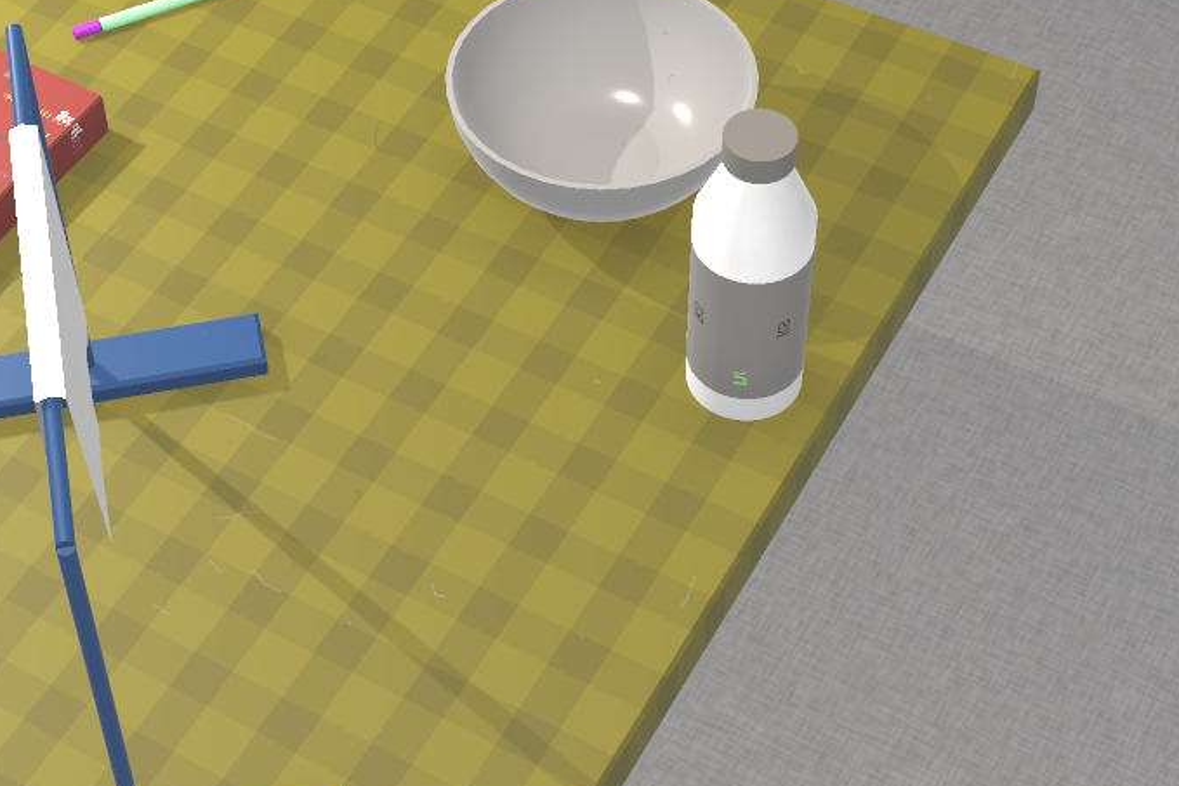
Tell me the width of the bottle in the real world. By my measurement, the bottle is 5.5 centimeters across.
5.5 centimeters
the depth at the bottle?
Roughly 117.2 centimeters
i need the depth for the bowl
Roughly 140.6 centimeters
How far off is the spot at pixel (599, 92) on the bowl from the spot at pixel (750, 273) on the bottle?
Roughly 25.3 centimeters
